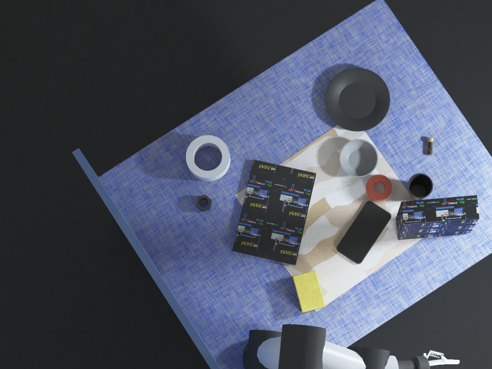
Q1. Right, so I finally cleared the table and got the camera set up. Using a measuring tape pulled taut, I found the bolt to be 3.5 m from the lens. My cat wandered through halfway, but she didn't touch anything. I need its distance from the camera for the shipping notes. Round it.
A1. 3.5 m.

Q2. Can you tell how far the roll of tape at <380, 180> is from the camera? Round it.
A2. About 3.5 m.

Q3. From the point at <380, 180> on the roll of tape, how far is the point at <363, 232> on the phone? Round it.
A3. About 0.1 m.

